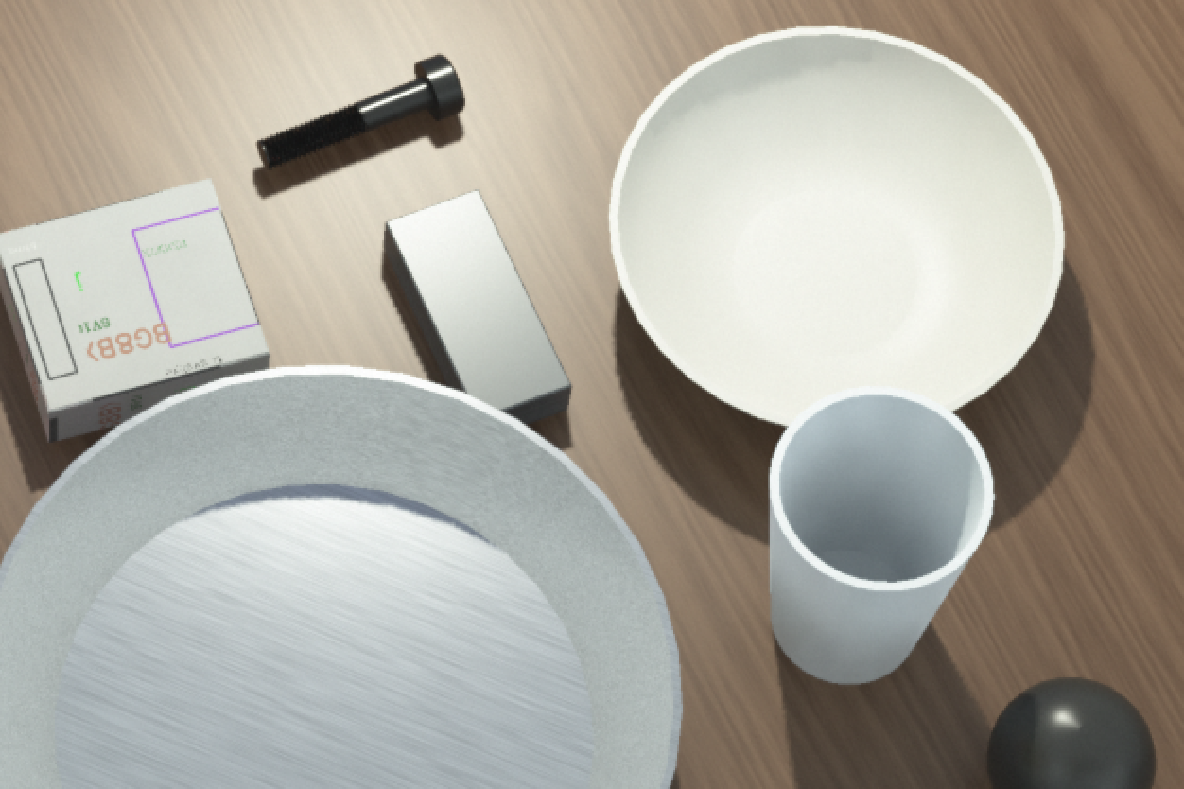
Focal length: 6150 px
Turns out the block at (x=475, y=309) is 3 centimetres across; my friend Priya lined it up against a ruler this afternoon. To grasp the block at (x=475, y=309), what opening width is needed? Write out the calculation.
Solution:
Real size = 3.0 cm, as given
No estimate is needed, so the answer is 3.0 cm.
